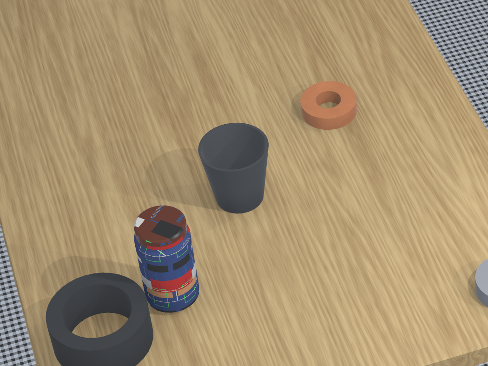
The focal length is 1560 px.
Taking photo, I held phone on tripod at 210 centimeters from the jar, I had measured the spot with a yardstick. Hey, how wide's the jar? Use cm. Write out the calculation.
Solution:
Distance from the camera = 210.0 cm (as stated)
Opposite edges: (139, 264), (193, 253)
Apparent span = sqrt((193 - 139)^2 + (264 - 253)^2) = 55 px
Real span = distance from the camera * apparent span / focal length = 210.0 * 55 / 1560 = 7.4 cm
